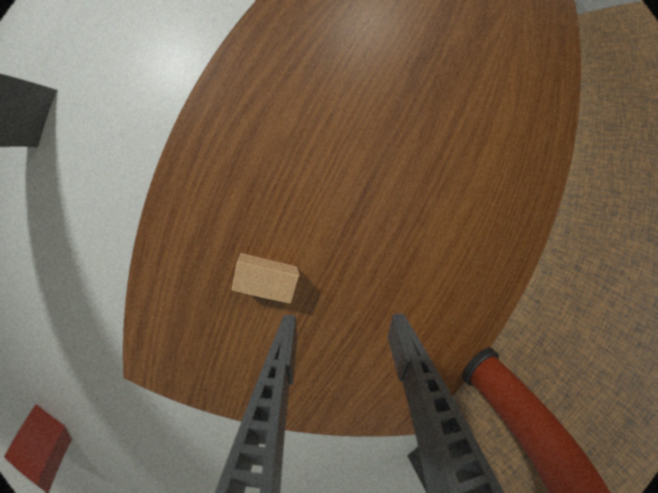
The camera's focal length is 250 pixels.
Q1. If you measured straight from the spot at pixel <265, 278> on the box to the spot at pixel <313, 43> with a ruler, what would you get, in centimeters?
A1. 25.5

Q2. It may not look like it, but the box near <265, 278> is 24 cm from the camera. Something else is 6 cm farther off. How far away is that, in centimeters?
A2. 30

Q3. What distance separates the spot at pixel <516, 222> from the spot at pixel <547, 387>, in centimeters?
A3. 32.8

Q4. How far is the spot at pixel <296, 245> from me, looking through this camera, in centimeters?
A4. 26.6

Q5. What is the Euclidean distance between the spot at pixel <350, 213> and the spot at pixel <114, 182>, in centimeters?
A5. 103.8

